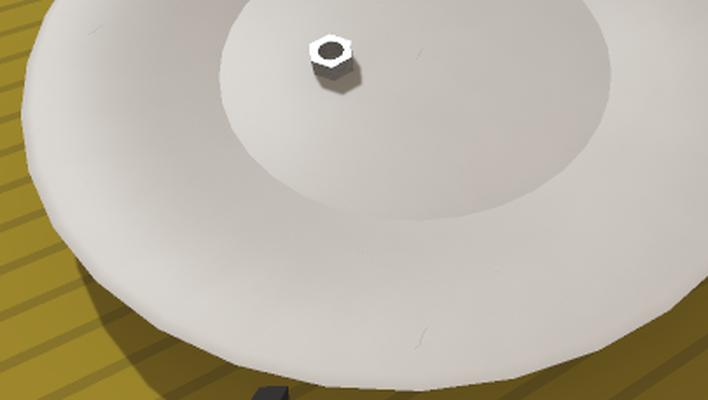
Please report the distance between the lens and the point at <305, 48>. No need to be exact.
0.21 meters
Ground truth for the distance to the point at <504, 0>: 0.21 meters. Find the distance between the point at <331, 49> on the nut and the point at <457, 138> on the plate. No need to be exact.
0.05 meters
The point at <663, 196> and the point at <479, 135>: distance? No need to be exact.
0.06 meters
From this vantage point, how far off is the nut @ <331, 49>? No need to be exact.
0.2 meters
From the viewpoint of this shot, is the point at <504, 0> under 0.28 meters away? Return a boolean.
true
